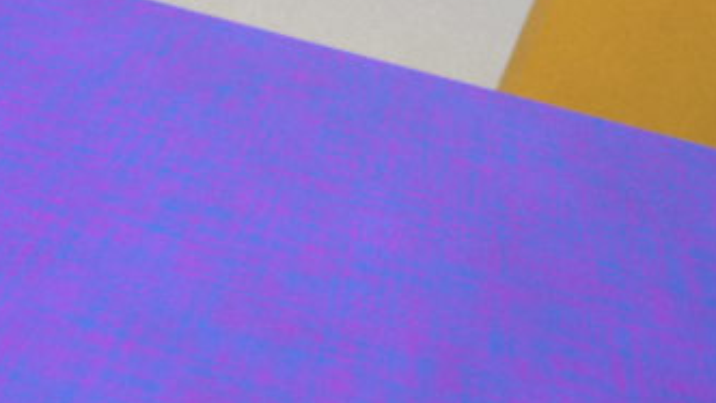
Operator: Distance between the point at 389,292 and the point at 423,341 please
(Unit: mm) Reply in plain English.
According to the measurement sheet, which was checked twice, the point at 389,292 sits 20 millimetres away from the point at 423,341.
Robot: The stated value is 20 millimetres.
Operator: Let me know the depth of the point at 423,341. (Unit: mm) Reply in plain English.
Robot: The camera is 231 millimetres from the point at 423,341.
